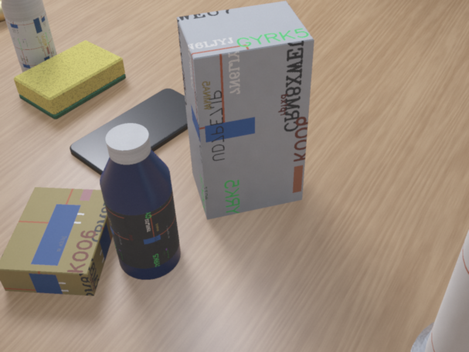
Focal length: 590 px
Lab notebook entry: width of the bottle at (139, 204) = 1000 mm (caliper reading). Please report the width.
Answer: Roughly 50 mm. The 1000 mm figure must have the wrong number or unit.
